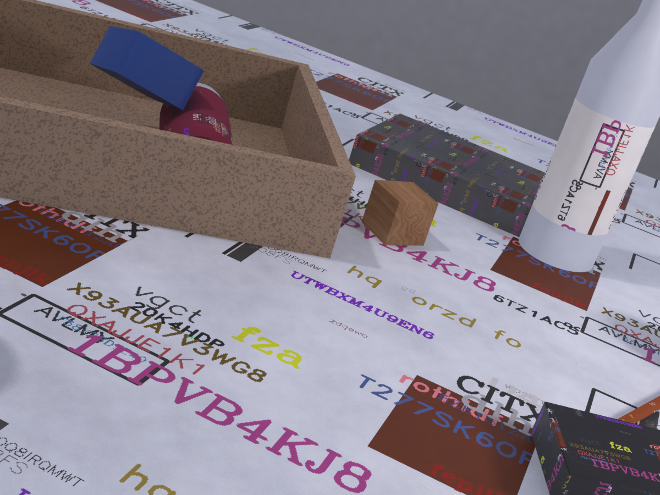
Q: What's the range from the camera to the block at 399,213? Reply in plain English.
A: The depth is 84.3 cm.
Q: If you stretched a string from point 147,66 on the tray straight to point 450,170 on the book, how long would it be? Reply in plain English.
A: Around 33.5 cm, point to point.
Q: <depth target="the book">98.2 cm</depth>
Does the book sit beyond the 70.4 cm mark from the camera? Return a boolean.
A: True
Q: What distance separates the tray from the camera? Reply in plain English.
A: Depth: 80 cm.
